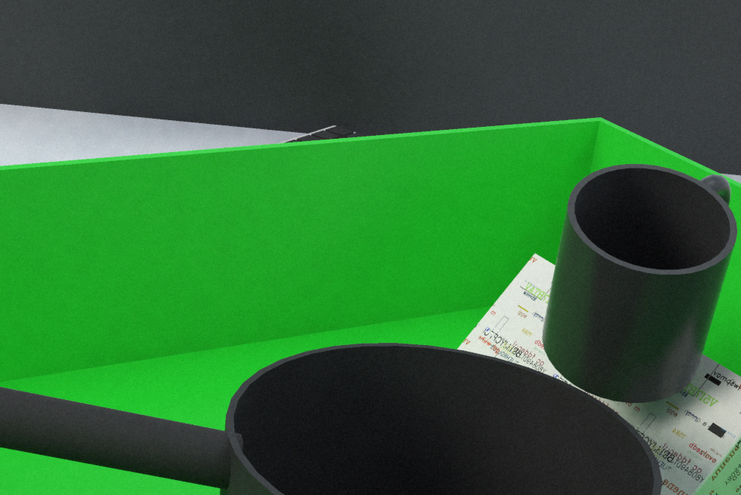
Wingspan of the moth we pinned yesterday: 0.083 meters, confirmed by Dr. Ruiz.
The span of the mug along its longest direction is 0.106 meters.
